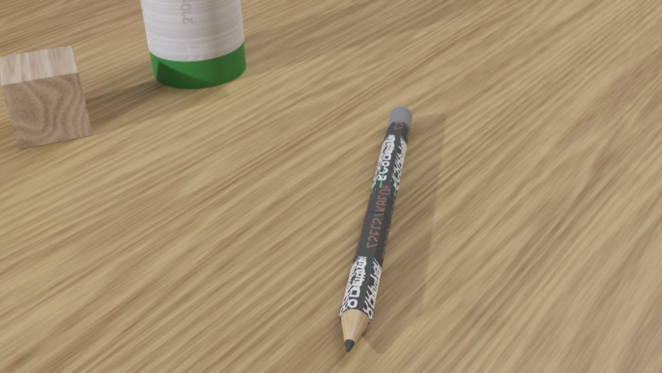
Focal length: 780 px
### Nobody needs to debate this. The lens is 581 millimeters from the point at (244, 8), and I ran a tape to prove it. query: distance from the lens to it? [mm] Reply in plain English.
No need to estimate: it's 581 millimeters.

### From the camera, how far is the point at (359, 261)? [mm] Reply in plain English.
306 millimeters.

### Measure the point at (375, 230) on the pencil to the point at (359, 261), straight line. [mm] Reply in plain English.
I get 22 millimeters.

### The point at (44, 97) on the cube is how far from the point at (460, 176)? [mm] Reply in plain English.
215 millimeters

